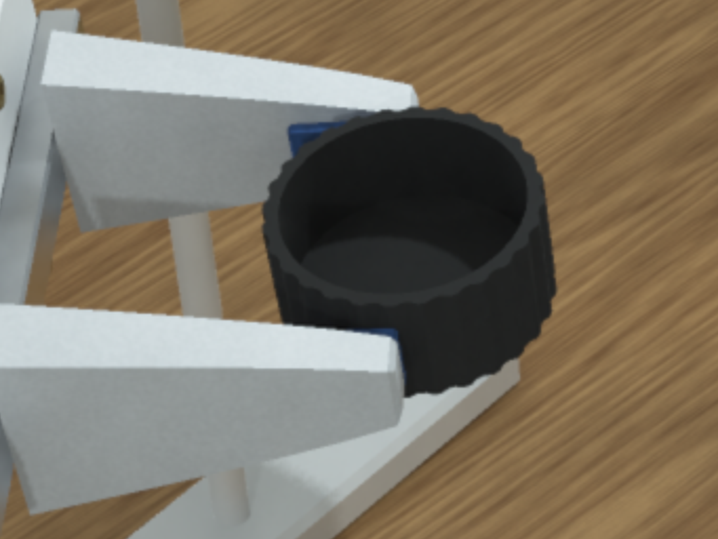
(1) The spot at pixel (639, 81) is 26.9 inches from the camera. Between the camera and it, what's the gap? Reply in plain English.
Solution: I'll go with the given 26.9 inches.
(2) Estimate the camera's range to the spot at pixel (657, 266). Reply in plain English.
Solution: Depth: 25 inches.
